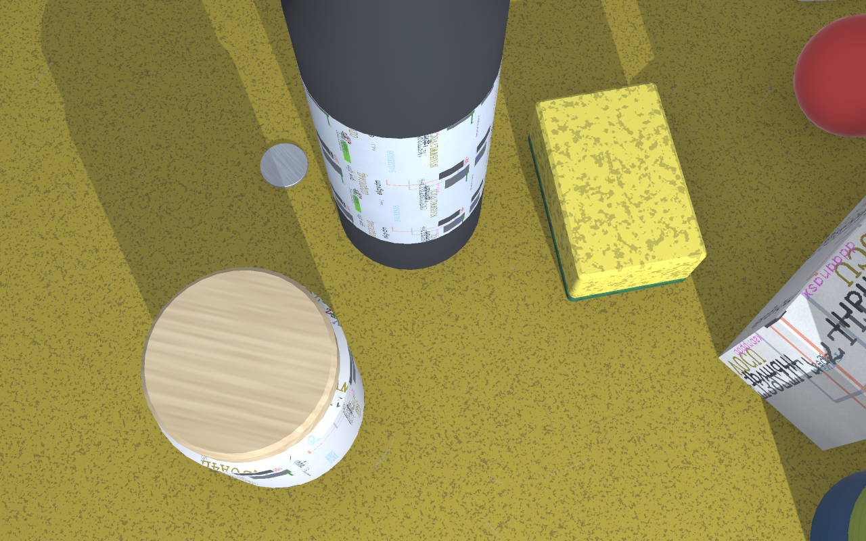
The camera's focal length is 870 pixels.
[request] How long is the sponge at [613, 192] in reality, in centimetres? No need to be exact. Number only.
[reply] 10
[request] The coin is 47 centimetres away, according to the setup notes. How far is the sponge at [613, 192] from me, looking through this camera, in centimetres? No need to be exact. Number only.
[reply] 42
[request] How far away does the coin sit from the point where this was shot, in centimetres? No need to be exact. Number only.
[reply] 47
